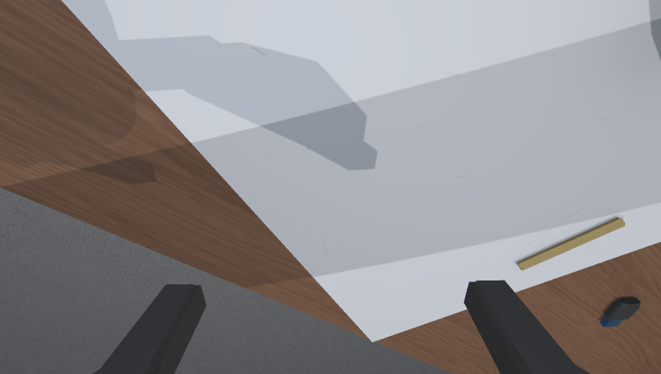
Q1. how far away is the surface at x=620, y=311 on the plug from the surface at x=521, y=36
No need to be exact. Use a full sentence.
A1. Measured point to point, the surface at x=620, y=311 on the plug and the surface at x=521, y=36 are 24 centimetres apart.

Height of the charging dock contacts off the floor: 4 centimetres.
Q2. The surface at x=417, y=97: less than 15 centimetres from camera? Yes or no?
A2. yes

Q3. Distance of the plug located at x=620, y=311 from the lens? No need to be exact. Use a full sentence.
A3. Along the camera's viewing axis, the plug located at x=620, y=311 is 22 centimetres out.

